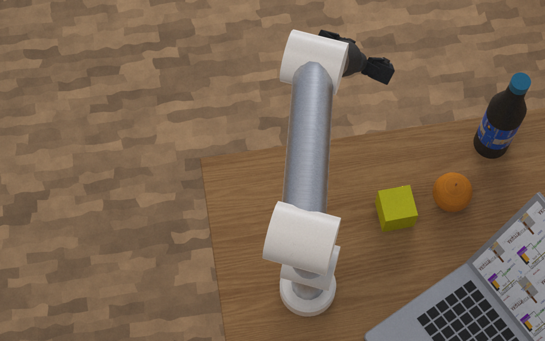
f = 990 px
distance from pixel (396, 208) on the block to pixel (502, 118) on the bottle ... 0.22 m
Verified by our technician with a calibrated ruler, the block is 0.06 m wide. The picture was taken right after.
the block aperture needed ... 0.06 m
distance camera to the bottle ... 1.51 m
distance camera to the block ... 1.55 m
